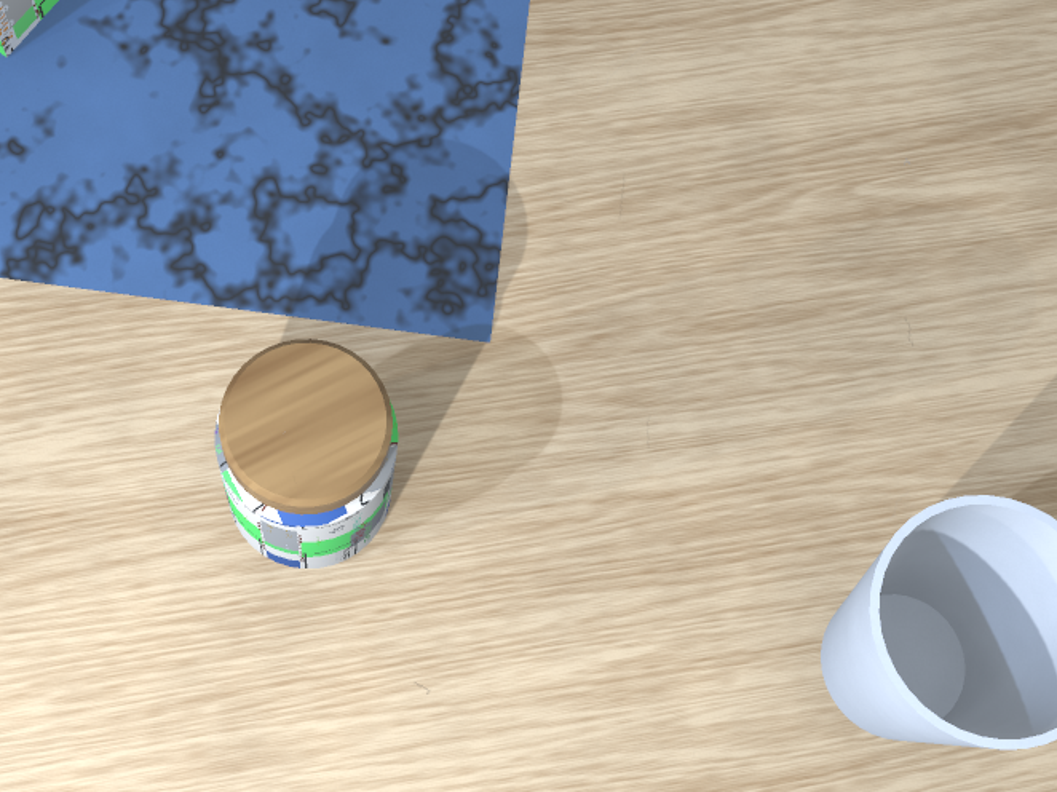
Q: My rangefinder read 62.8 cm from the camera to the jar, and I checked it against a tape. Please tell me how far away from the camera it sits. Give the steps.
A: Depth ≈ 62.8 cm, as given
Answer: 62.8 cm
